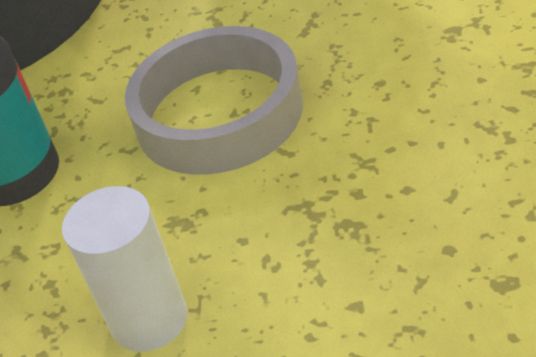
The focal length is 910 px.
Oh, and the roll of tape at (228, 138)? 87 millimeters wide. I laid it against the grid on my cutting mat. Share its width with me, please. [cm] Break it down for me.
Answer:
Real size = 8.7 cm, as given
Answer: 8.7 cm
